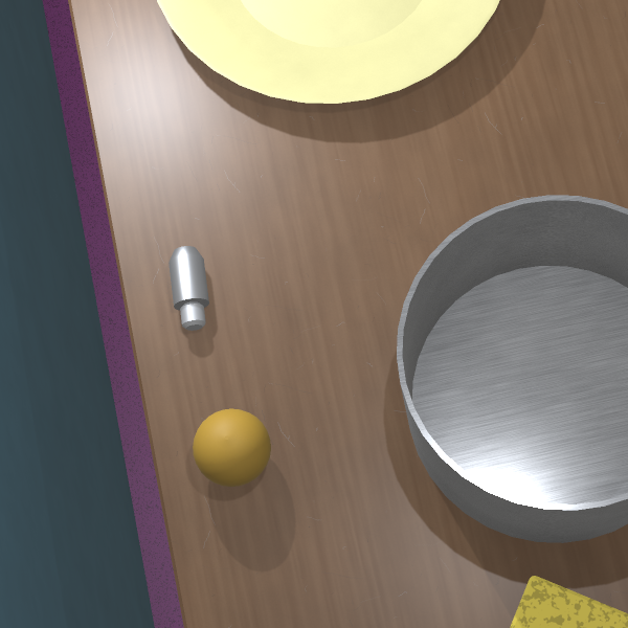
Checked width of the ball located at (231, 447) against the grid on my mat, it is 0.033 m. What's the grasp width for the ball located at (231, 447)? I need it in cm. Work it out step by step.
Physical size = 3.3 cm (as stated)
There's nothing to calculate: the width is 3.3 cm.
